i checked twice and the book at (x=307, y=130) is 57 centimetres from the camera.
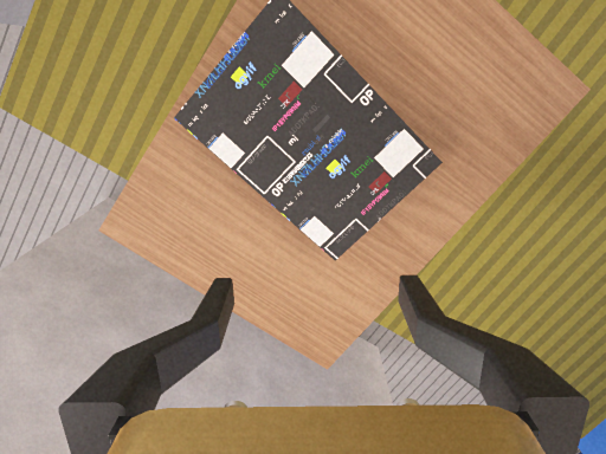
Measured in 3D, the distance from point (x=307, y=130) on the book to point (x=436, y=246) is 28 centimetres.
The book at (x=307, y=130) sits 57 centimetres from the camera.
